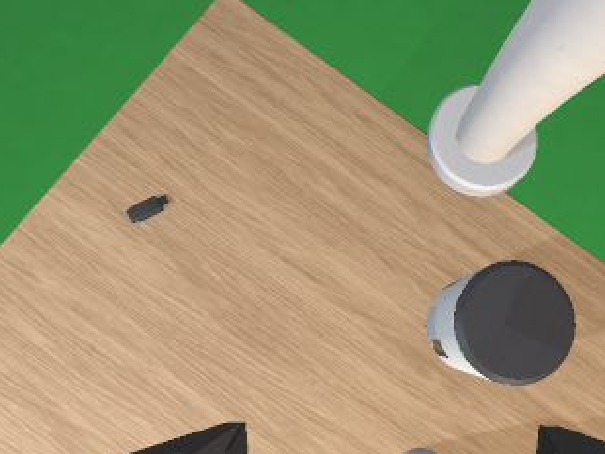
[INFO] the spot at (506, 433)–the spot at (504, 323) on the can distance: 143 millimetres.
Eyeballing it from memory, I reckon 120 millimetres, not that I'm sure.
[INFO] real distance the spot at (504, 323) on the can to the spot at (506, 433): 143 millimetres.
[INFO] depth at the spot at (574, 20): 157 millimetres.
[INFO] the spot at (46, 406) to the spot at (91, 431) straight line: 37 millimetres.
